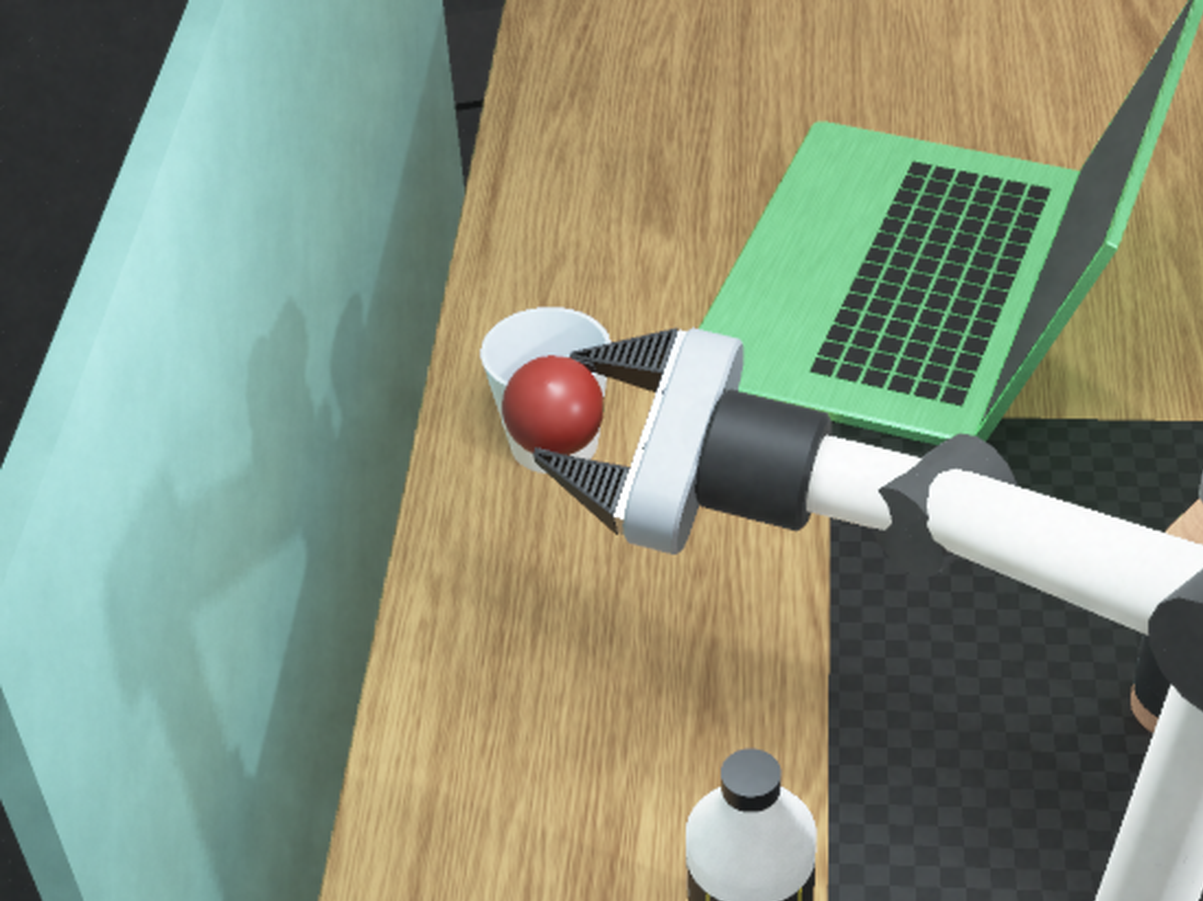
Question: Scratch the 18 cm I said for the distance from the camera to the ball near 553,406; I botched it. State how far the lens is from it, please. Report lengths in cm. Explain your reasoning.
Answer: True size ≈ 5.5 cm
Opposite edges: (502, 405), (603, 405)
Size in the image = 603 - 502 = 101 px
Focal length ≈ 2130 px
Distance = focal length · true size / size in the image = 2130 · 5.5 / 101 = 116.0 cm
